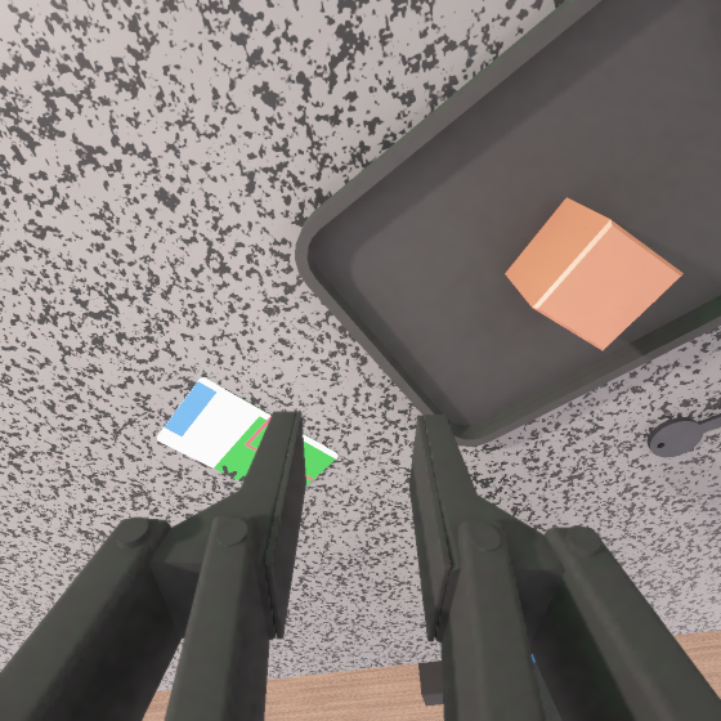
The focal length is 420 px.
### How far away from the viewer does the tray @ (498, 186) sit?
16 cm

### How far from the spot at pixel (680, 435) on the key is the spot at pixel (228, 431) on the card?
24 cm

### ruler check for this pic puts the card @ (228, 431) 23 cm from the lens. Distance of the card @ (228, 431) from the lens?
23 cm

